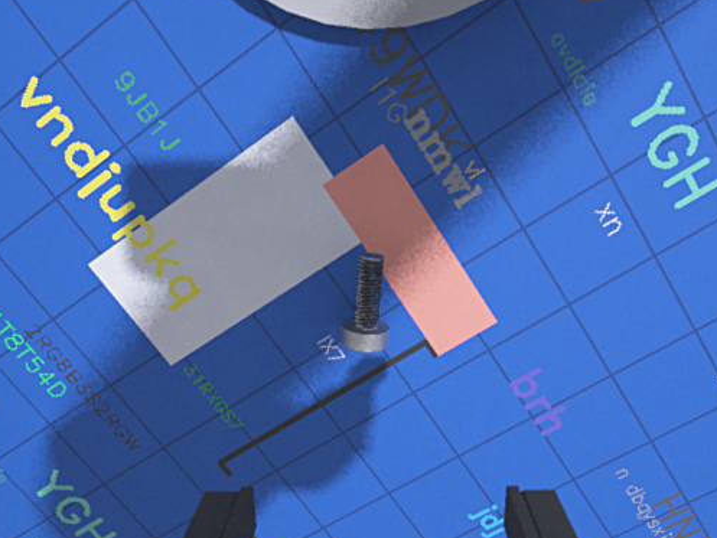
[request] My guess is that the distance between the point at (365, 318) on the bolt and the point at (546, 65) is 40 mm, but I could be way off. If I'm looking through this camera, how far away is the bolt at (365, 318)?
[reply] 207 mm
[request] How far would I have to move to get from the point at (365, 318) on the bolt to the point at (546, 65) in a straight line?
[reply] 112 mm
